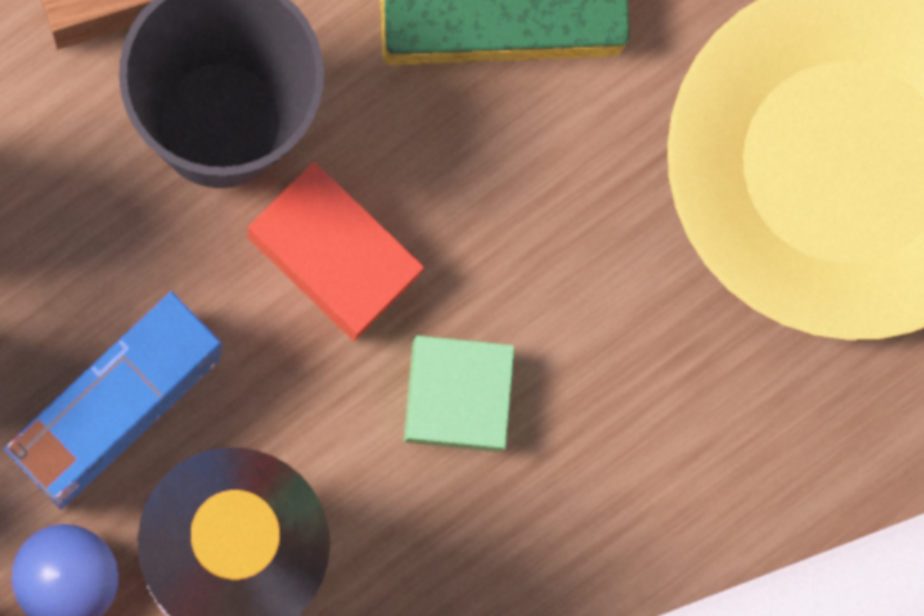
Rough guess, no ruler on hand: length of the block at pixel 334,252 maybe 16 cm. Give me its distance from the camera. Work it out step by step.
Physical size ≈ 6.1 cm
Edge pixels: (279, 198), (388, 304)
Size in the image = √((388 − 279)² + (304 − 198)²) = 152 px
Focal length ≈ 3210 px
Depth = focal length × physical size / size in the image = 3210 × 6.1 / 152 = 128.8 cm
